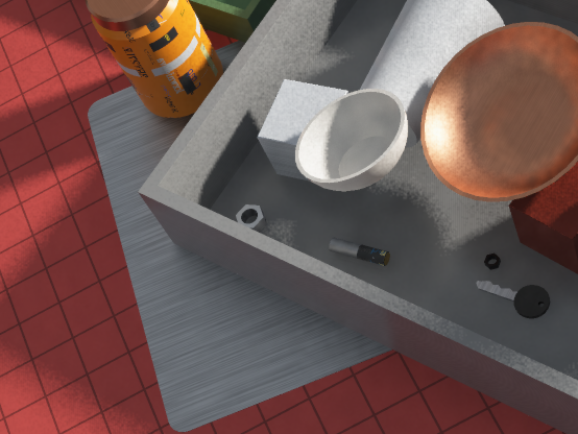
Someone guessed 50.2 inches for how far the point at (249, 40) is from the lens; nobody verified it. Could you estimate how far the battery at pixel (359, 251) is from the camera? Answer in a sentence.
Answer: The depth of the battery at pixel (359, 251) is 42.2 inches.
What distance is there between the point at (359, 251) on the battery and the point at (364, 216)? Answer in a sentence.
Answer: A straight line from the point at (359, 251) on the battery to the point at (364, 216) would be 1.4 inches long.
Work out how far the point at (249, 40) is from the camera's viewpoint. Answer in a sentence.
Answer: Along the camera's viewing axis, the point at (249, 40) is 44 inches out.
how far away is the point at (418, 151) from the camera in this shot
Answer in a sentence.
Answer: The depth of the point at (418, 151) is 43.8 inches.
